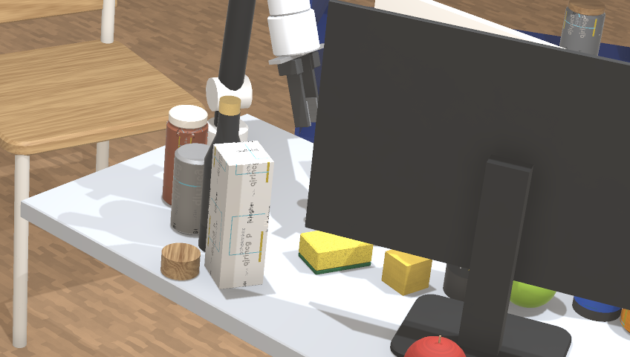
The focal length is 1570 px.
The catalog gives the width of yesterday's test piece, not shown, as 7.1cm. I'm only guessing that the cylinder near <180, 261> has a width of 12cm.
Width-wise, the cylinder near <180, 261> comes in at 5cm.
